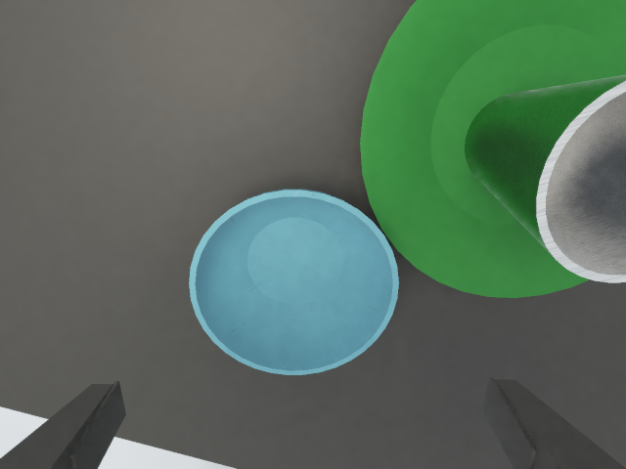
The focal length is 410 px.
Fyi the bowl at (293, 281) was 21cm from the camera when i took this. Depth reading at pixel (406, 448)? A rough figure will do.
around 26cm
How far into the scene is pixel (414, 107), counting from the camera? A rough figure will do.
around 18cm
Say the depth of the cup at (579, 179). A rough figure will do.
around 17cm
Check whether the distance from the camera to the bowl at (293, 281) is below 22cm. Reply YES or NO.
YES
